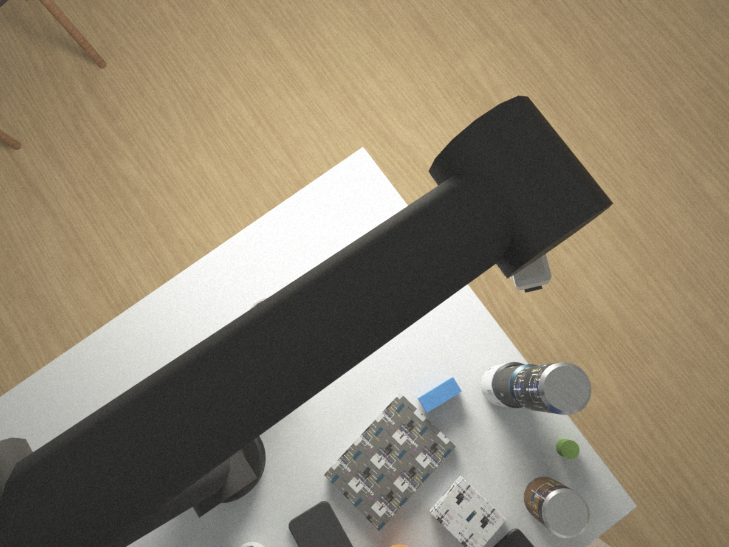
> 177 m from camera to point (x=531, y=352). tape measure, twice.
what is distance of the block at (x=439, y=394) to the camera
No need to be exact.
96 cm
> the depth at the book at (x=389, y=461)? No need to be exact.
96 cm
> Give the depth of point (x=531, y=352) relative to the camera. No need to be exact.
I think there's been a mix-up: it looks like 177 cm, not 177 m.
